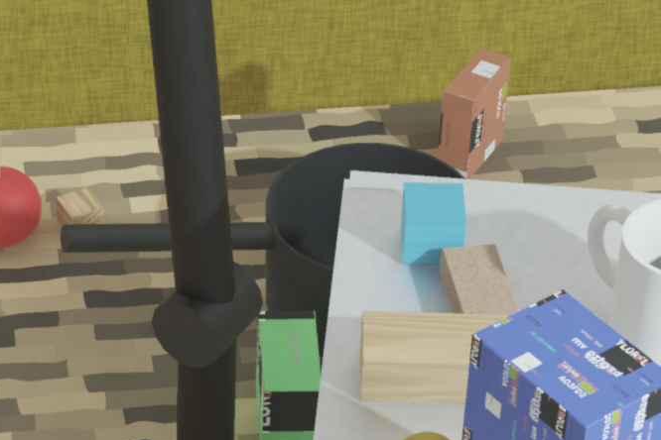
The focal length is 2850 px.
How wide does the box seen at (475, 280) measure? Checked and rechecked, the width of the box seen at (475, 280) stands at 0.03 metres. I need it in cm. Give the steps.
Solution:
Physical span = 3.0 cm (given)
There's nothing to calculate: the width is 3.0 cm.
